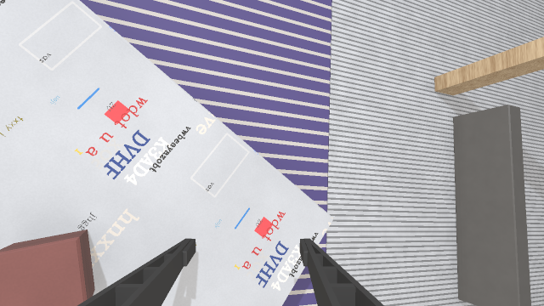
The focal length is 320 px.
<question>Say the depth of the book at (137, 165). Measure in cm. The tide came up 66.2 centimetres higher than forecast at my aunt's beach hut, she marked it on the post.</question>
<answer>15.6 centimetres</answer>
